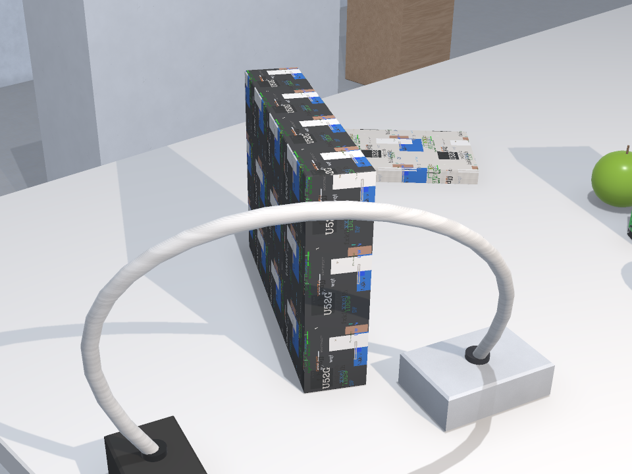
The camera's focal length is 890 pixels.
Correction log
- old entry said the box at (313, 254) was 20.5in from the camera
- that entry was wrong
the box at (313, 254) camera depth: 26.5in
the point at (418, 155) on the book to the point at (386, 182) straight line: 2.6in
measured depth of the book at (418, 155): 45.1in
